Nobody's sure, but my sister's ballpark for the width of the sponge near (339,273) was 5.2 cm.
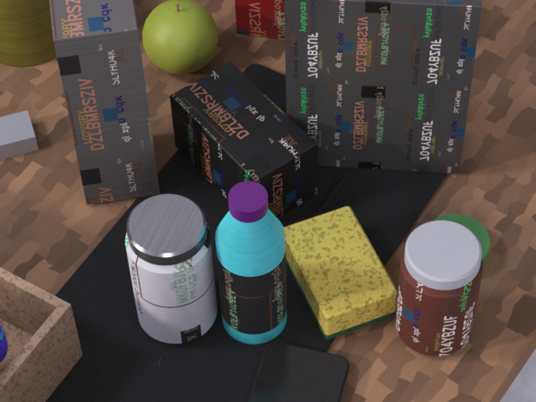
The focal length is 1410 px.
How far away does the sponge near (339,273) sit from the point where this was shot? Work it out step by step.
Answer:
Physical size ≈ 7.1 cm
Opposite edges: (300, 291), (375, 253)
Size in the image = √((375 - 300)² + (291 - 253)²) = 84 px
Distance from the camera = focal length · physical size / size in the image = 1410 · 7.1 / 84 = 119.2 cm
